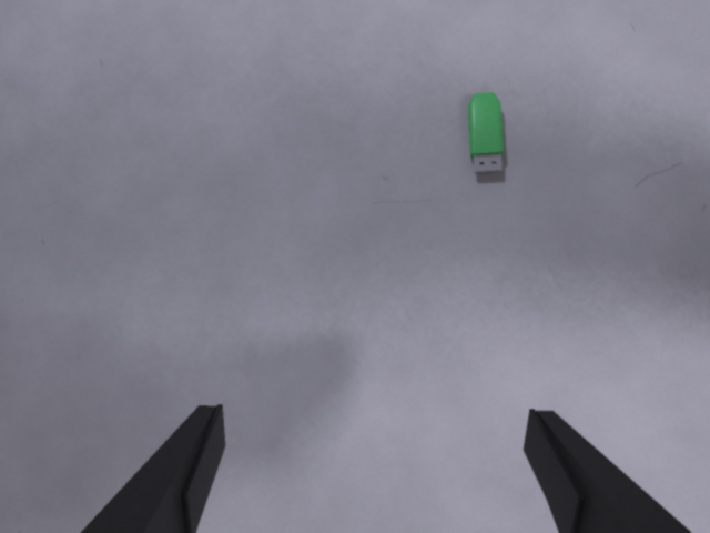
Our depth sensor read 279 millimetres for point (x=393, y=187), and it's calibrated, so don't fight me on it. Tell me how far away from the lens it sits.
279 millimetres.
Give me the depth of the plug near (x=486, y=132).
About 266 millimetres.
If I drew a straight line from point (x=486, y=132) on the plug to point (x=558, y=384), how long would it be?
About 132 millimetres.
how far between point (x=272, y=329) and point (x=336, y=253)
About 54 millimetres.
